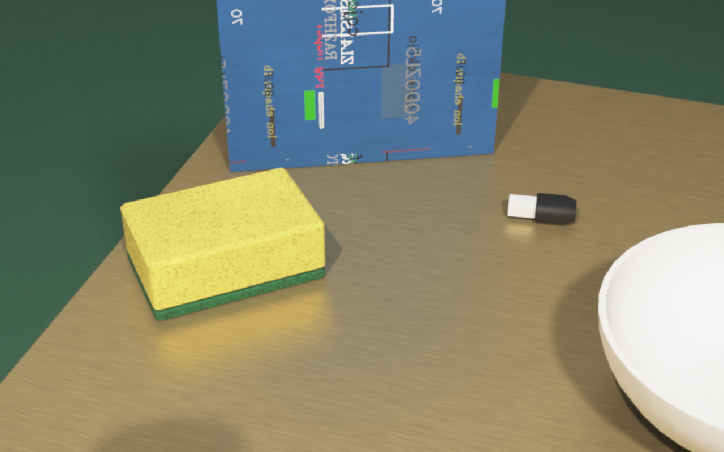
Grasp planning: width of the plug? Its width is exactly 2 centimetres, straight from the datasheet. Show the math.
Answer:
True size = 2.0 cm (as stated)
So the width is 2.0 cm.
